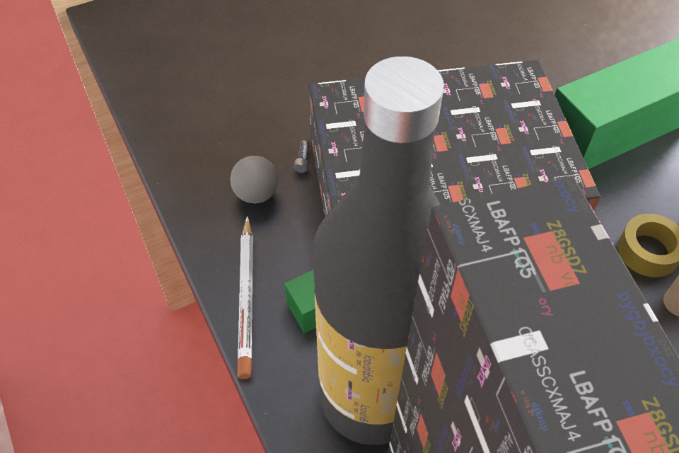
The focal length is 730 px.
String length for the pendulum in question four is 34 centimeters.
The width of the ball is 3.8 centimeters.
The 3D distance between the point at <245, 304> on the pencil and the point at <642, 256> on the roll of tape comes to 31 centimeters.
